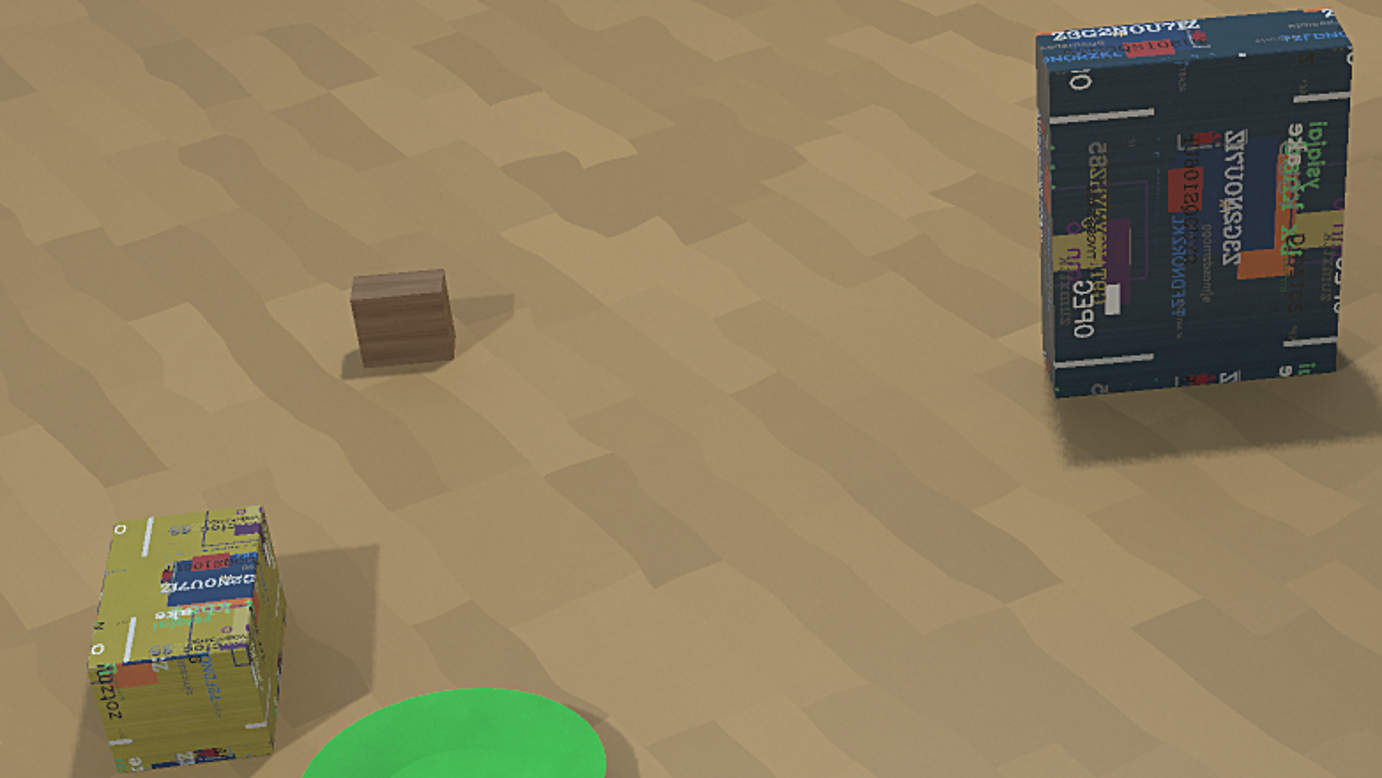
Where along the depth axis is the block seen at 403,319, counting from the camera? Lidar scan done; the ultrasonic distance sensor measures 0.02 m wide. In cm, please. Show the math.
Real size: about 5.8 cm
Opposite edges: (356, 322), (451, 314)
Apparent size = sqrt((451 - 356)^2 + (322 - 314)^2) = 95 px
Focal length: about 2620 px
Depth = focal length * real size / apparent size = 2620 * 5.8 / 95 = 160.0 cm
